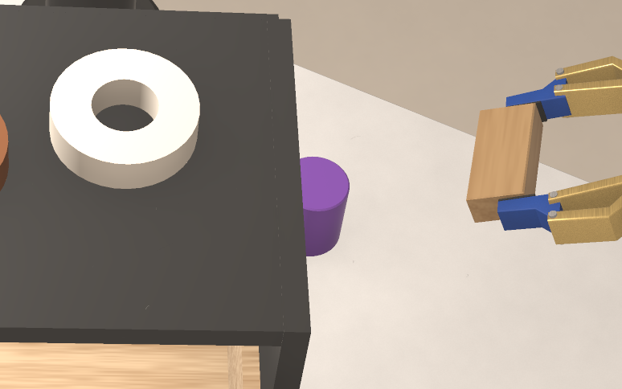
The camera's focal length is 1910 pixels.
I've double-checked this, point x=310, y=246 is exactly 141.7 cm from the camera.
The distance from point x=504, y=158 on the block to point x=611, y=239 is 10.5 cm.
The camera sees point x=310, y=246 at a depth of 141.7 cm.
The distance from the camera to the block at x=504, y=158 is 134.2 cm.
